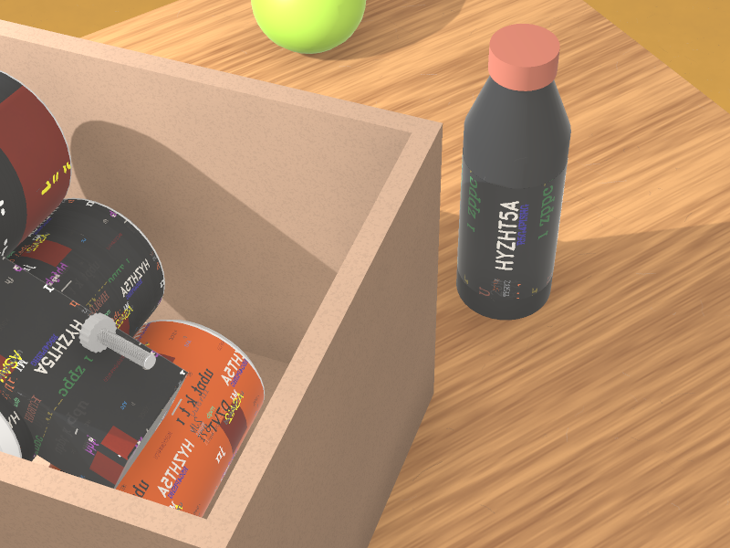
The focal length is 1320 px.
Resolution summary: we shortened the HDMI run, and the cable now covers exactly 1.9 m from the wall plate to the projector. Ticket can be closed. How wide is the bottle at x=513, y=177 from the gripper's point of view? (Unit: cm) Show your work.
Distance from the camera ~ 60.6 cm
Opposite edges: (462, 165), (565, 177)
Span in the image = sqrt((565 - 462)**2 + (177 - 165)**2) = 104 px
Real span = distance from the camera * span in the image / focal length = 60.6 * 104 / 1320 = 4.8 cm
